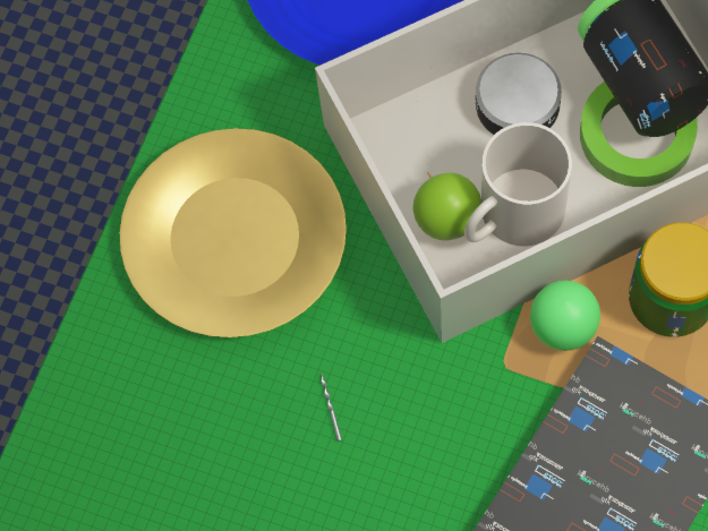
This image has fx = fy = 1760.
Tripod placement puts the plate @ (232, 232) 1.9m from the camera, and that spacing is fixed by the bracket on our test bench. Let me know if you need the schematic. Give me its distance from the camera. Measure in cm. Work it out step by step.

Distance ≈ 190.0 cm (given)
So the depth is 190.0 cm.
